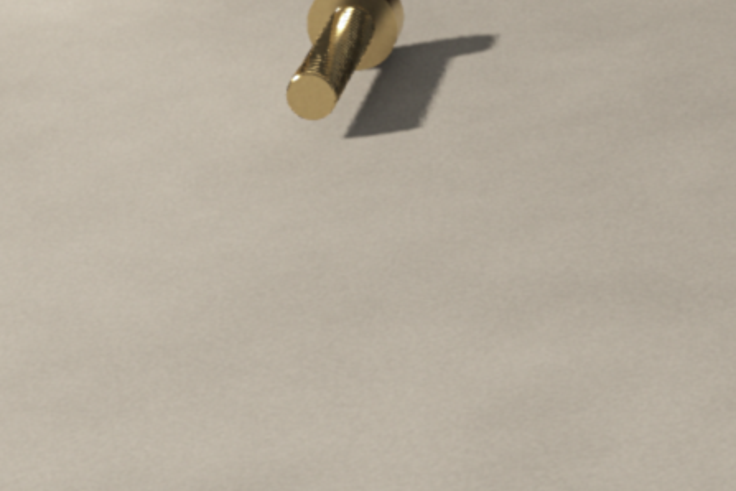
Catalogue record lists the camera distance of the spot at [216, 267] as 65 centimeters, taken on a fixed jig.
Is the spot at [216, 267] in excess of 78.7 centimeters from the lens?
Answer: No.
